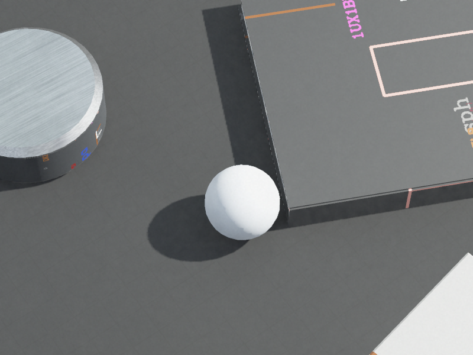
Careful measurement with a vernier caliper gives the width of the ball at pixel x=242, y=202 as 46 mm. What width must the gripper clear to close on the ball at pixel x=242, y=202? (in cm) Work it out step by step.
True span = 4.6 cm (as stated)
So the width is 4.6 cm.
